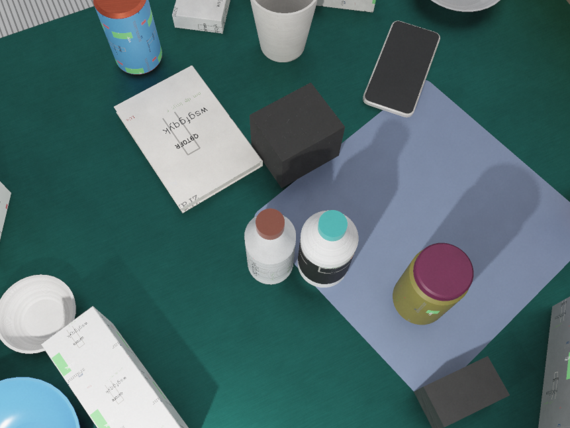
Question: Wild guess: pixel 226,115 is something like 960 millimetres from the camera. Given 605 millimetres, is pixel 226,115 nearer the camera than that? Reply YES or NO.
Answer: NO

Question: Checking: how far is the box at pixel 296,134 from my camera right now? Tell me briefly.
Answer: In camera coordinates, the box at pixel 296,134 has a depth of 721 millimetres.

